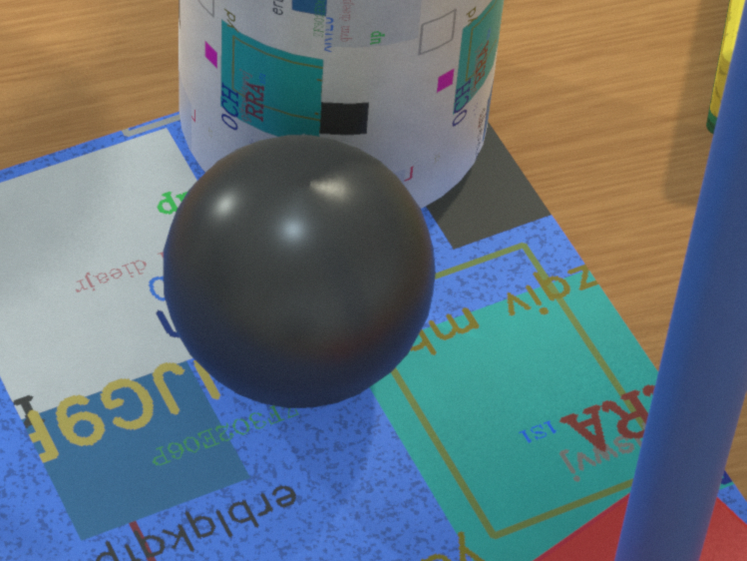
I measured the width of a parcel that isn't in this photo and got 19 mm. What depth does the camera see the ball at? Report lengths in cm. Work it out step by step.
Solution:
Actual span ≈ 6.5 cm
Edges: (164, 271), (435, 271)
Apparent span = 435 - 164 = 271 px
Focal length ≈ 2660 px
Depth = focal length × actual span / apparent span = 2660 × 6.5 / 271 = 63.8 cm
